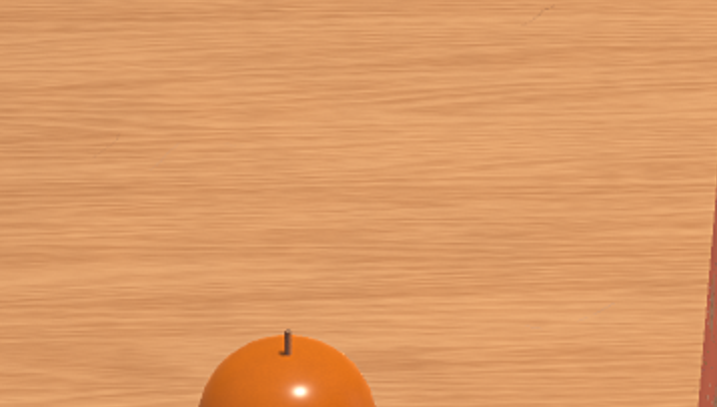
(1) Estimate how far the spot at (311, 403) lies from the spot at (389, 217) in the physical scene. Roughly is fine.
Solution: Around 0.2 metres
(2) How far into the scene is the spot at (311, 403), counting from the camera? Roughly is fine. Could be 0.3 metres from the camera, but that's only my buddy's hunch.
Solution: Around 1.4 metres
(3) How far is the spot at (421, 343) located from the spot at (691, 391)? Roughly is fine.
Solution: Around 0.1 metres
